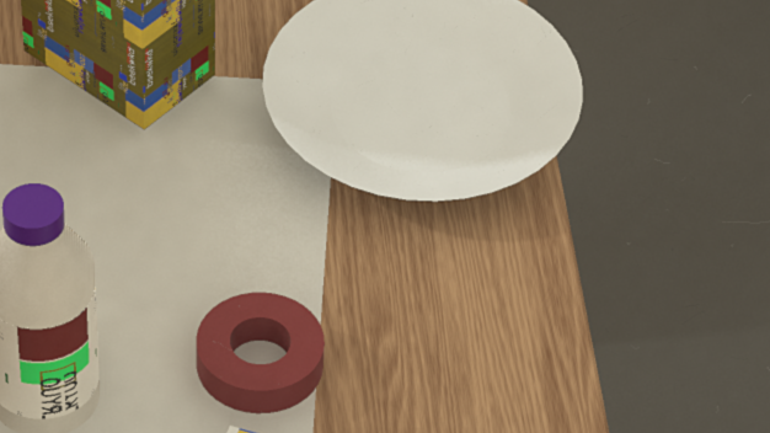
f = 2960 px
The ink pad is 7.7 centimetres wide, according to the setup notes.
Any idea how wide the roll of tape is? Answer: Approx. 7 centimetres.
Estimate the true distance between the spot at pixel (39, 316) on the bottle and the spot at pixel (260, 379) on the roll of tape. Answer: Approx. 14 centimetres.
